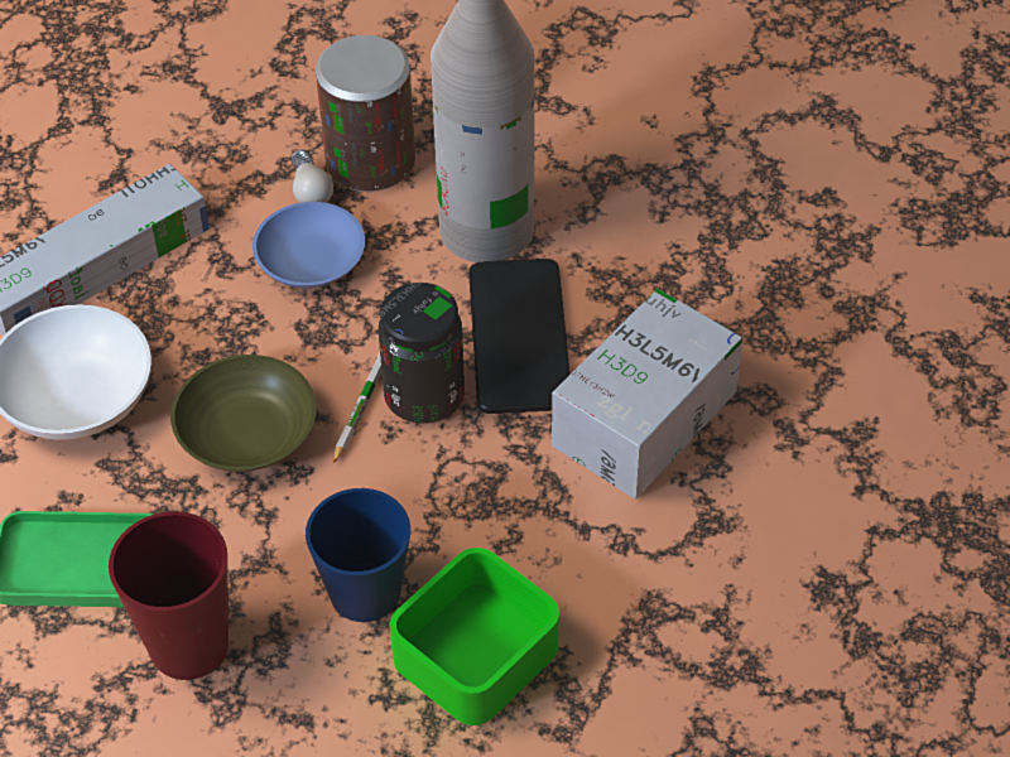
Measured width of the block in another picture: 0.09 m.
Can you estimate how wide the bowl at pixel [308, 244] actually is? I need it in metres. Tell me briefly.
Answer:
Around 0.09 m, I'd say.
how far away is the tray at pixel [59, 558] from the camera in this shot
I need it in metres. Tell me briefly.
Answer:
Depth: 1.47 m.
